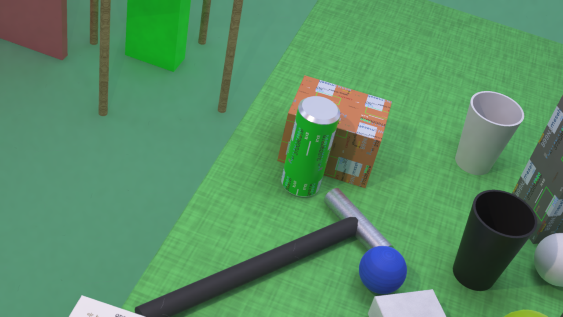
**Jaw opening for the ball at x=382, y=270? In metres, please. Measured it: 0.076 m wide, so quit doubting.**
0.076 m.

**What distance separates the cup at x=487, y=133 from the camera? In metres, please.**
1.493 m.

